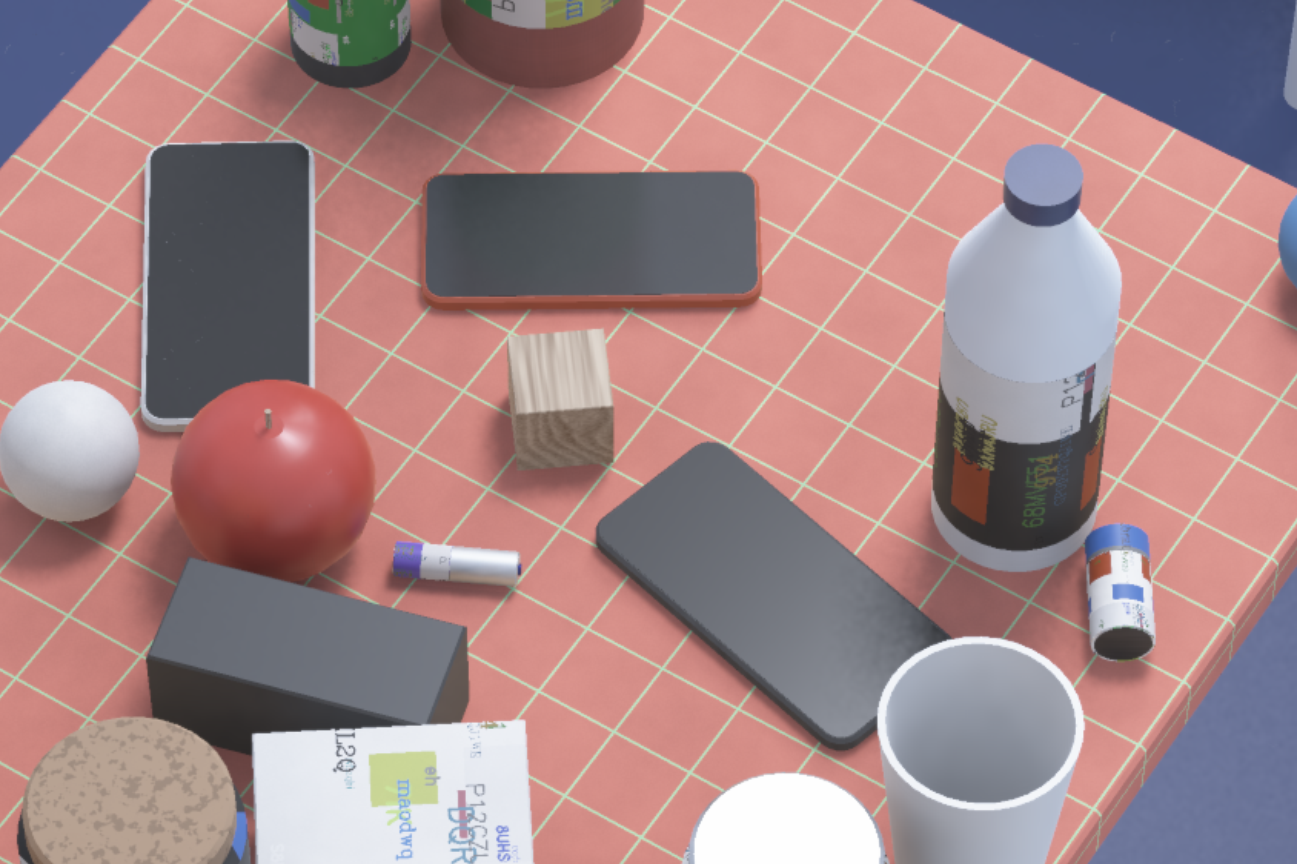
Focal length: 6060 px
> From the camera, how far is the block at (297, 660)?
2.36 m
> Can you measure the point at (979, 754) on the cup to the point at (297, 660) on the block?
0.27 m
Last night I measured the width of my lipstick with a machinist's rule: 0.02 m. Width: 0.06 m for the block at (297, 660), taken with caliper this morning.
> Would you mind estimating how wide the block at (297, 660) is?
0.06 m
